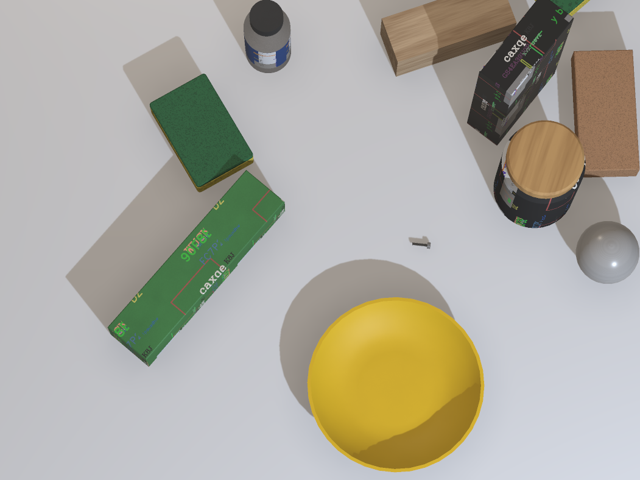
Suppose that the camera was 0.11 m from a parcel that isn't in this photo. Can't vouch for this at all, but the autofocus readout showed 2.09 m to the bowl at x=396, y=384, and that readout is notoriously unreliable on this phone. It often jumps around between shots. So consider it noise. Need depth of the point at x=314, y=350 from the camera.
Around 2.1 m.
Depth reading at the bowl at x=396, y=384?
Around 2.12 m.
